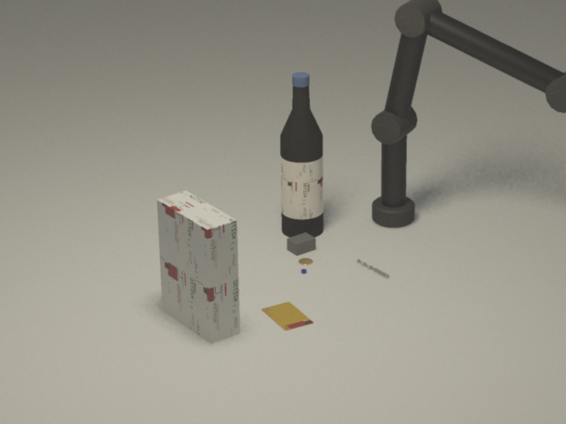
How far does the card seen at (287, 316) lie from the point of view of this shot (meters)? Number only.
3.1
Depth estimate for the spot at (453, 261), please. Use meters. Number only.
3.27
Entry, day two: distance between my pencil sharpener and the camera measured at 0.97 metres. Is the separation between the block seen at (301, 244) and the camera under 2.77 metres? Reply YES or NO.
NO
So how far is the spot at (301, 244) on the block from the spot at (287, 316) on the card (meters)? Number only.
0.23
